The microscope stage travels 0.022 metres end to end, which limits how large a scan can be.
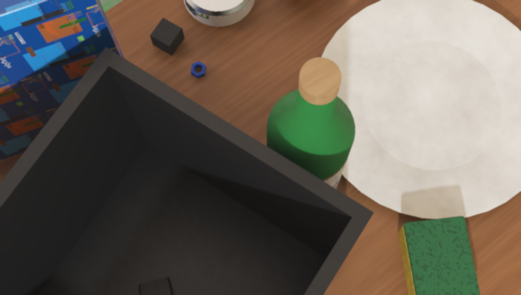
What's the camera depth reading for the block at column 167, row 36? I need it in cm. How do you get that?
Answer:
Physical size ~ 3.3 cm
Edge pixels: (154, 28), (180, 44)
Size in pixels = sqrt((180 - 154)**2 + (44 - 28)**2) = 31 px
Focal length ~ 750 px
Distance = focal length * physical size / size in pixels = 750 * 3.3 / 31 = 79.8 cm
